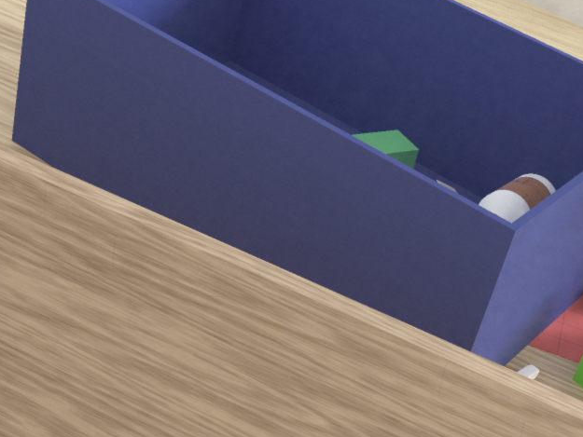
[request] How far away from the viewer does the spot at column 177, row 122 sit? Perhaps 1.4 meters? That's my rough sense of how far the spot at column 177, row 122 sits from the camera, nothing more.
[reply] 1.26 meters
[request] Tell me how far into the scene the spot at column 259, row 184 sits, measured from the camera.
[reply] 1.23 meters
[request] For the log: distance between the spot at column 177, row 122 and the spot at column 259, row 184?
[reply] 0.11 meters
